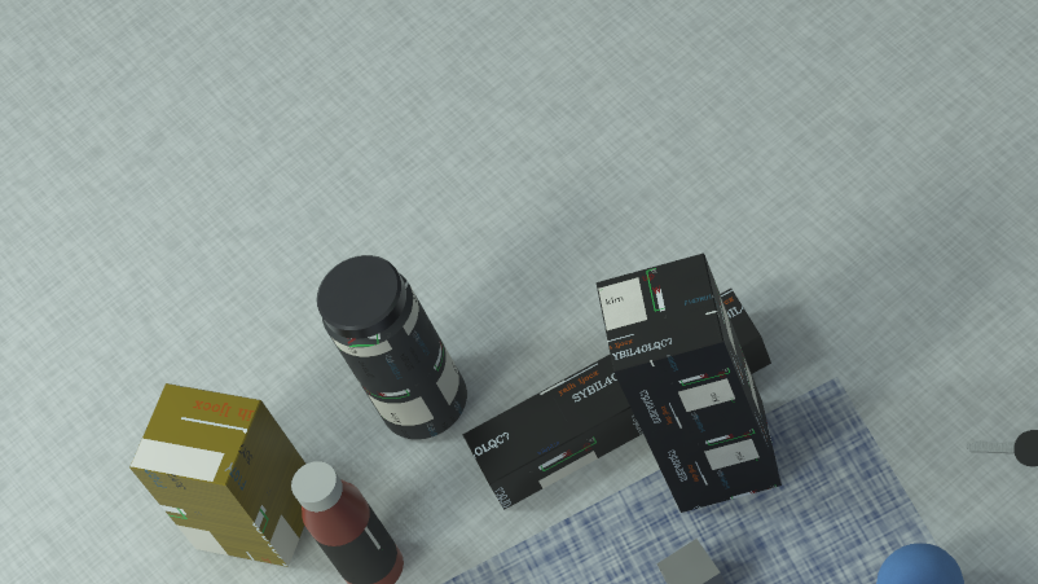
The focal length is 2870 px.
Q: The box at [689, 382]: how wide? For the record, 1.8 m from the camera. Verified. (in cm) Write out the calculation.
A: Depth ≈ 180.0 cm (as stated)
Endpoints: (630, 407), (746, 361)
Size in the image = √((746 − 630)² + (407 − 361)²) = 125 px
True size = depth × size in the image / focal length = 180.0 × 125 / 2870 = 7.8 cm
